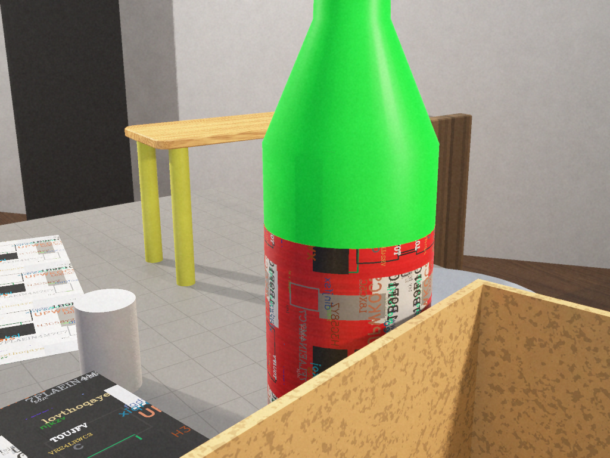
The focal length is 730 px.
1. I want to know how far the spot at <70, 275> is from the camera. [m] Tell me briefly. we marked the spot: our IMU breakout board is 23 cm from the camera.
The spot at <70, 275> sits about 0.682m away.
